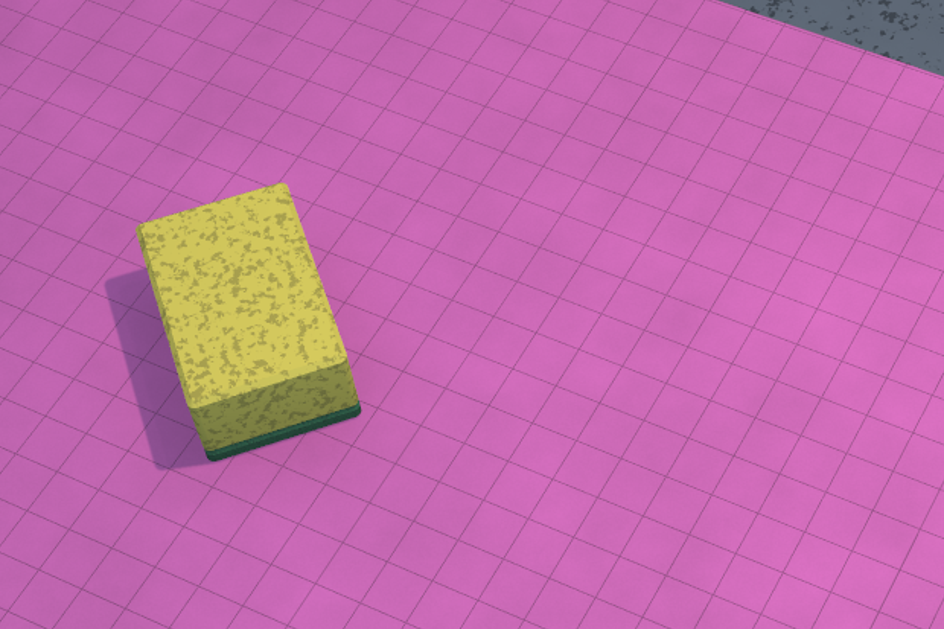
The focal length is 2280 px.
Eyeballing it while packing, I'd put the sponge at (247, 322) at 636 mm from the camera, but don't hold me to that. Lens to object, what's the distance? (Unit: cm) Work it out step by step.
Real size ≈ 5.6 cm
Endpoints: (170, 345), (325, 295)
Apparent size = √((325 - 170)² + (345 - 295)²) = 163 px
Depth = focal length · real size / apparent size = 2280 · 5.6 / 163 = 78.3 cm
